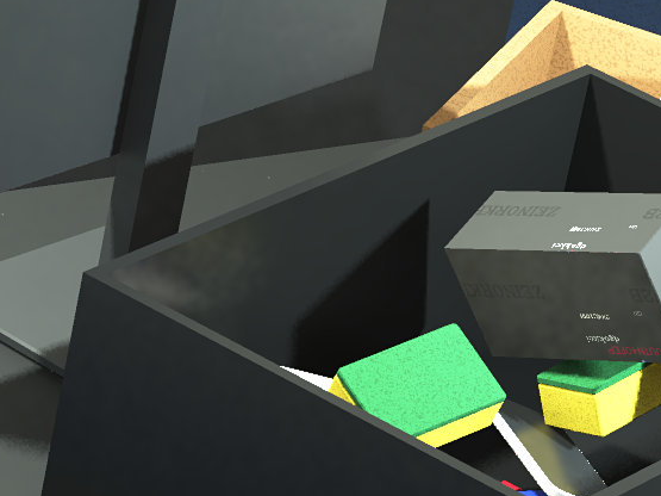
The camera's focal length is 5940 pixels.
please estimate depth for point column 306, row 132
5.81 m
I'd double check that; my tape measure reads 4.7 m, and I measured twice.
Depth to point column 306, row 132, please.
4.7 m
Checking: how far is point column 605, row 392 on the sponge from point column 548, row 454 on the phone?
0.05 m
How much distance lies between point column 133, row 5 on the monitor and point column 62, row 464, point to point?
0.32 m
